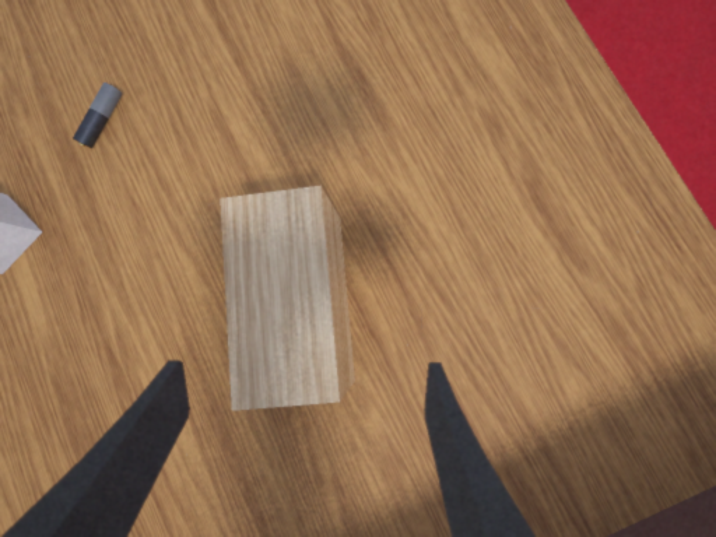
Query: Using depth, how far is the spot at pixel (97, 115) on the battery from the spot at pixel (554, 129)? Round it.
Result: 0.34 m
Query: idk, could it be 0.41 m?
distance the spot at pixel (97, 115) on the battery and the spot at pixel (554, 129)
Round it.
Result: 0.34 m
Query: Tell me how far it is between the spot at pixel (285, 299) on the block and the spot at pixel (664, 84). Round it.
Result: 1.1 m
